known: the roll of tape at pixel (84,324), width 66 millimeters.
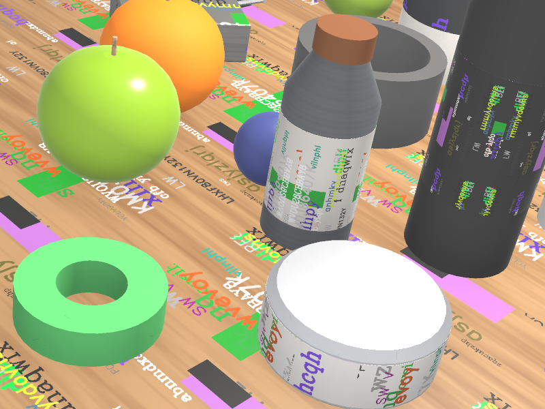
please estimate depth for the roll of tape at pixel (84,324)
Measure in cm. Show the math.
Physical size = 6.6 cm (given)
Endpoints: (13, 301), (166, 301)
Size in the image = 166 - 13 = 153 px
Focal length ≈ 980 px
Depth = focal length · physical size / size in the image = 980 · 6.6 / 153 = 42.3 cm
